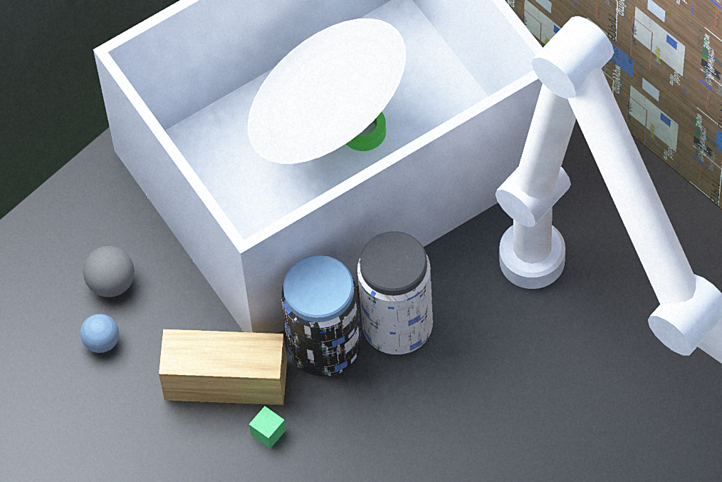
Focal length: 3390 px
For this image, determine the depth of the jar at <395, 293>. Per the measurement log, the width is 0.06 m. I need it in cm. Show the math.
Real span: about 6.0 cm (from the question)
Opposite edges: (360, 294), (431, 291)
Span in the image = sqrt((431 - 360)^2 + (294 - 291)^2) = 71 px
Depth = focal length * real span / span in the image = 3390 * 6.0 / 71 = 286.5 cm
